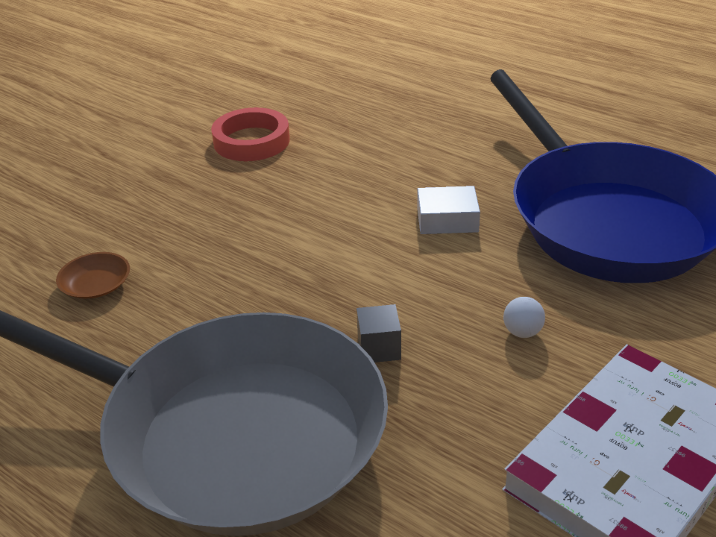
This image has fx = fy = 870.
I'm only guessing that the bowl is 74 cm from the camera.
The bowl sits 95 cm from the camera.
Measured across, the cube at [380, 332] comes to 4 cm.
